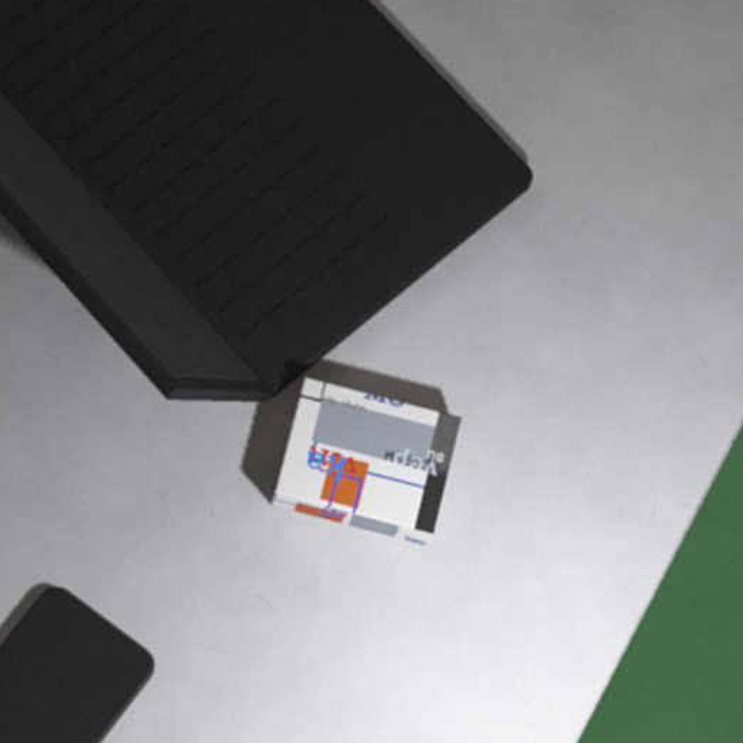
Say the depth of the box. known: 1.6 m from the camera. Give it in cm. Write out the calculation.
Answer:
Depth = 160.0 cm (given)
So the depth is 160.0 cm.
